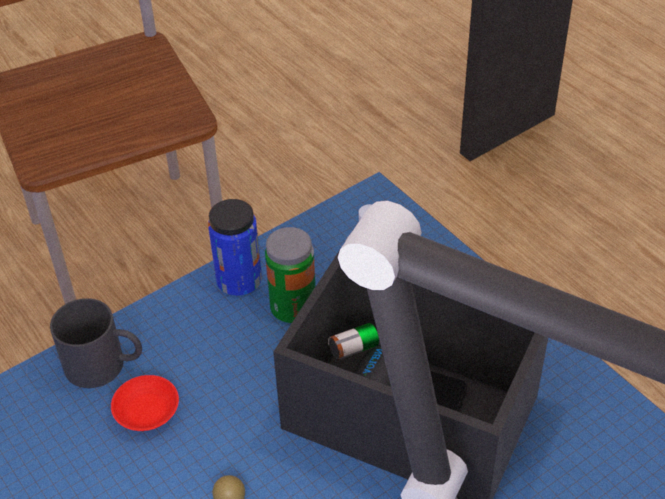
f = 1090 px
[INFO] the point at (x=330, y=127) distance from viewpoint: 304.3 cm
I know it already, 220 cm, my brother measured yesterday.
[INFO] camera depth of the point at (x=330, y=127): 220 cm
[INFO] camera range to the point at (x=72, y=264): 195.5 cm
